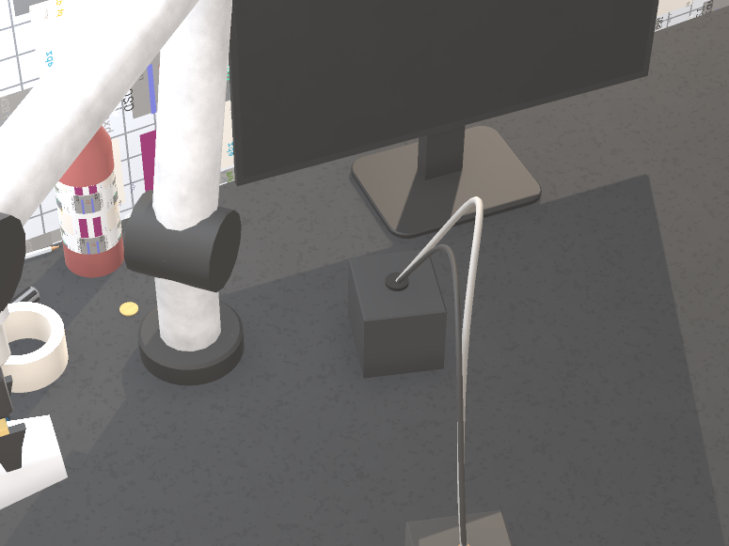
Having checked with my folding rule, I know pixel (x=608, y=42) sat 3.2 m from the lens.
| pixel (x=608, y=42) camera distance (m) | 3.2 |
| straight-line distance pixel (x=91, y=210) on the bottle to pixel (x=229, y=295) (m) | 0.3 |
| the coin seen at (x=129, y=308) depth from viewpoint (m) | 3 |
